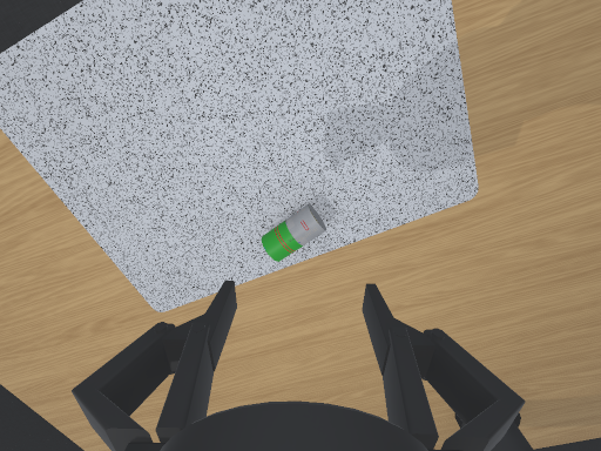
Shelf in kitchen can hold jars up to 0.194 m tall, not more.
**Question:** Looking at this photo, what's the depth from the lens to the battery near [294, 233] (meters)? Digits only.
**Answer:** 0.244

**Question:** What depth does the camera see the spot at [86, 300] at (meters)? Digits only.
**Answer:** 0.32

